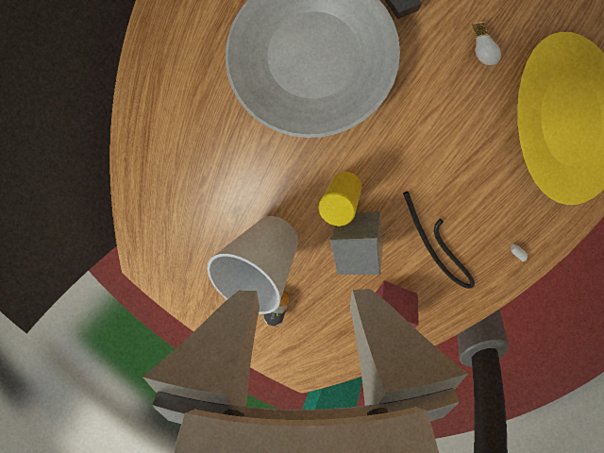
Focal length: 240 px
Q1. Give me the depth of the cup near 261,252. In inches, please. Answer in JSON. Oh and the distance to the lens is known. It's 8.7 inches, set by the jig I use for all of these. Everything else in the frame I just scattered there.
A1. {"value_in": 8.7}

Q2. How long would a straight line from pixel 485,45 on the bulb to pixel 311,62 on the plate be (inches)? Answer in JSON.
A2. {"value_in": 5.7}

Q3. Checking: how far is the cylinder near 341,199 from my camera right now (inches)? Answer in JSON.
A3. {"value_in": 7.4}

